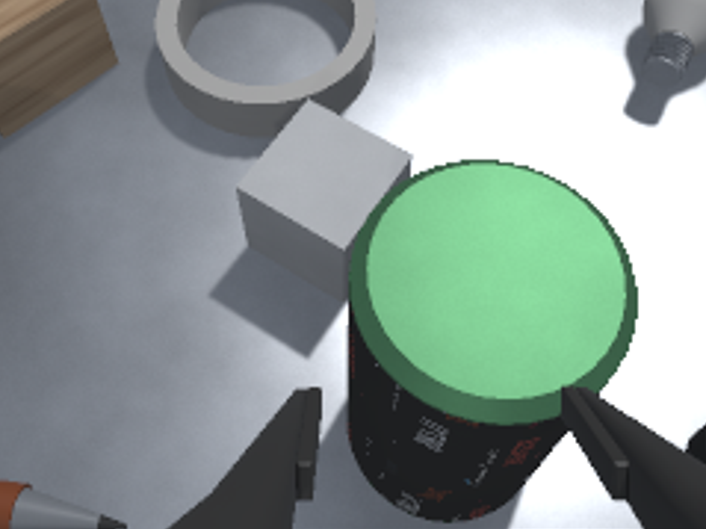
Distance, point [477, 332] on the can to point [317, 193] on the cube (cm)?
It's about 11.8 centimeters.
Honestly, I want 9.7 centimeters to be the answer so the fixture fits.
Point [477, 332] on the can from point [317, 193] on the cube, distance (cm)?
Straight line: 11.8 centimeters.
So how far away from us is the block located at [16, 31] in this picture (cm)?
The depth is 31.7 centimeters.
